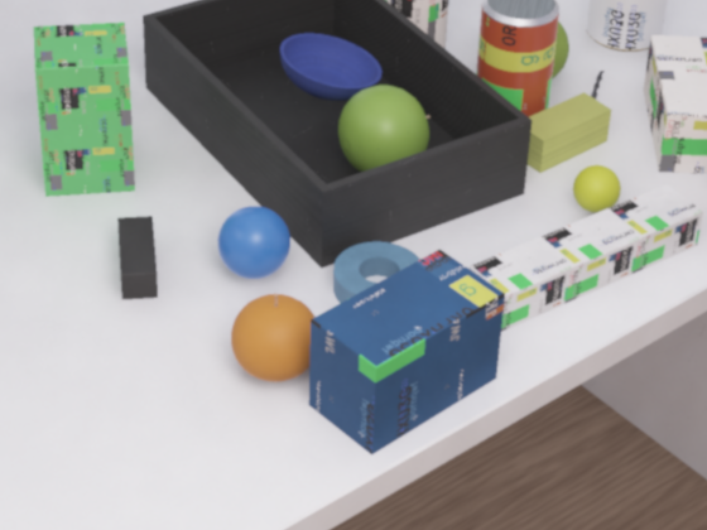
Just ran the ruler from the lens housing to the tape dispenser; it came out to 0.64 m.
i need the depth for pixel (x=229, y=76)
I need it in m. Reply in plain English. 1.7 m.
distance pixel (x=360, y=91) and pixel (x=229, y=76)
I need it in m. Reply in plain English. About 0.18 m apart.
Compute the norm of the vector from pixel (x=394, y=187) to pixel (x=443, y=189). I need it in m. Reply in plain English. roughly 0.05 m
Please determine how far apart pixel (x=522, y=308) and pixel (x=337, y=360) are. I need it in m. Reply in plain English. ~0.19 m
